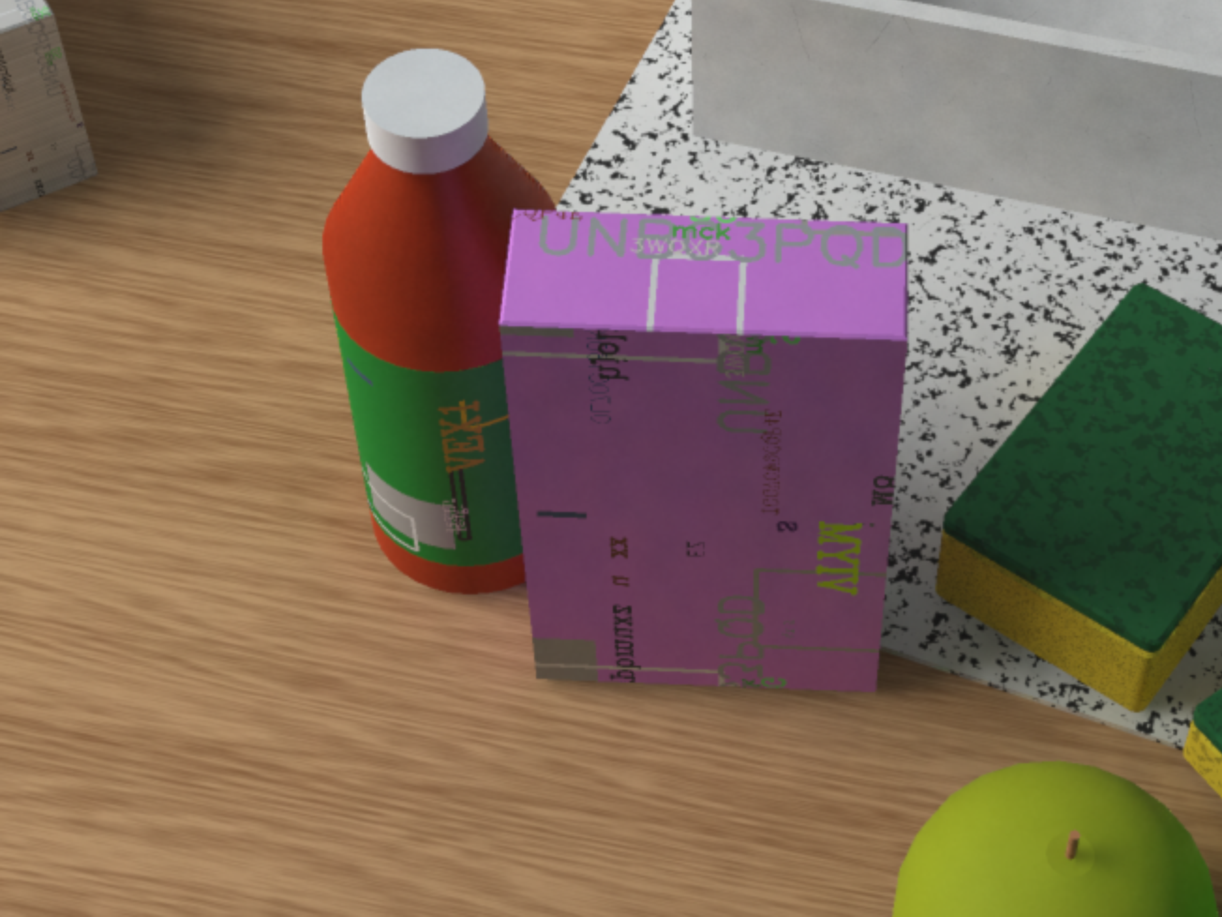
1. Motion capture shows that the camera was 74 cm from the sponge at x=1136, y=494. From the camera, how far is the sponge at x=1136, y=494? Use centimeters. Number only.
74
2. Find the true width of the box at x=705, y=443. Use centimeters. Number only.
10
